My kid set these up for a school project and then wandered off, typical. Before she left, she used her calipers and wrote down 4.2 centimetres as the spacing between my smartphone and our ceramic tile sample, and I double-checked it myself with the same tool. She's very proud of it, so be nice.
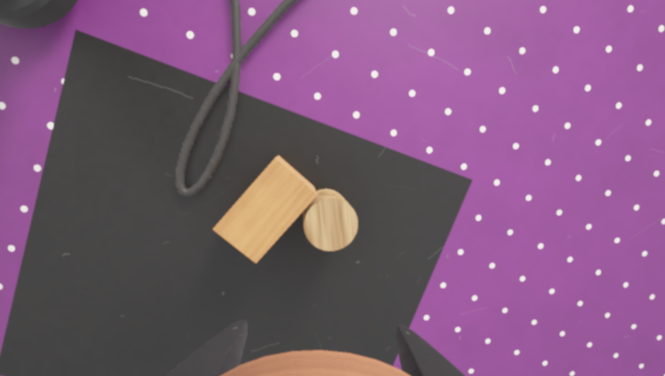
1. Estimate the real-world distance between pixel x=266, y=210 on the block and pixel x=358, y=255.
Pixel x=266, y=210 on the block and pixel x=358, y=255 are 9.7 centimetres apart.
